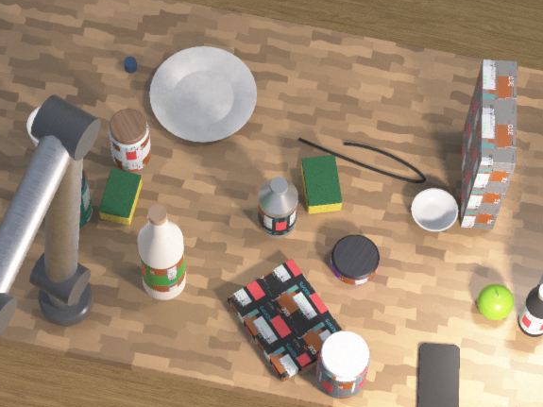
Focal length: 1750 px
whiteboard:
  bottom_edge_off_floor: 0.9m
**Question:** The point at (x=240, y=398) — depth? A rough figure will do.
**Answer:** 3.8m.

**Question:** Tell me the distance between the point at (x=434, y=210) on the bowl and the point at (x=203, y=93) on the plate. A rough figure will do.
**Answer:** 0.5m.

